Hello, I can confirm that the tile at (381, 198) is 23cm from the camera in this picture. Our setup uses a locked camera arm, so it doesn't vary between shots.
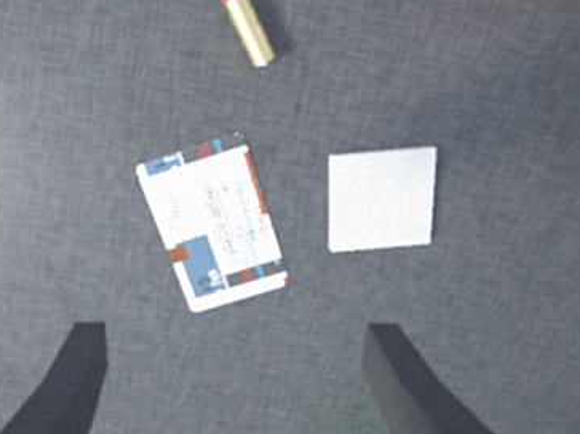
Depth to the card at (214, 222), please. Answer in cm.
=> 22.3cm
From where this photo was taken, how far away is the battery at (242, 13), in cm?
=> 18.5cm
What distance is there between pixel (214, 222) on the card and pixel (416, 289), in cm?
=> 10.6cm
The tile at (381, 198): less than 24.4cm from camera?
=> Yes
